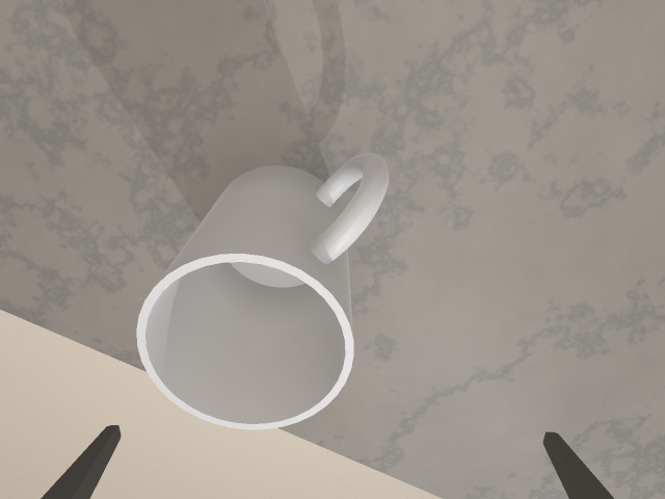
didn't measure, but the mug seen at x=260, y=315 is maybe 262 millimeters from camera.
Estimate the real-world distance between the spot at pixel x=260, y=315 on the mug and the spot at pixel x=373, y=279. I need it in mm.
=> about 72mm
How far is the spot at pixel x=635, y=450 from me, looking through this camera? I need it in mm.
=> about 327mm
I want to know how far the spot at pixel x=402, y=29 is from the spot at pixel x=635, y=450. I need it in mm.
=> about 333mm
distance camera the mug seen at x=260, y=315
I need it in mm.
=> about 237mm
